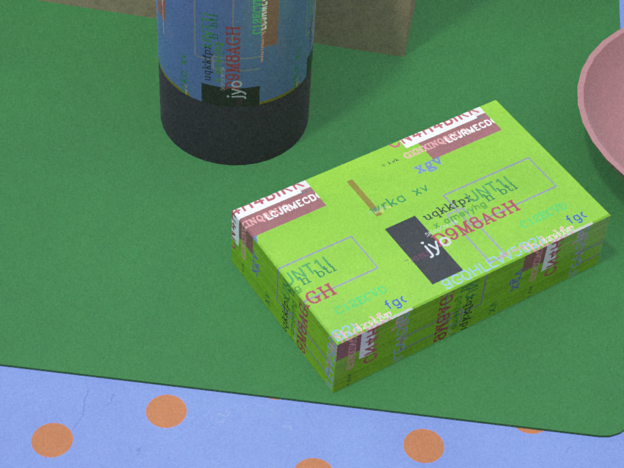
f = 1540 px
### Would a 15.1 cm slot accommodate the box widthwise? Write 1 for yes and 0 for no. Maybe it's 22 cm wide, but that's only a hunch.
1

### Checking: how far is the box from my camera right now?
Approx. 68.8 cm

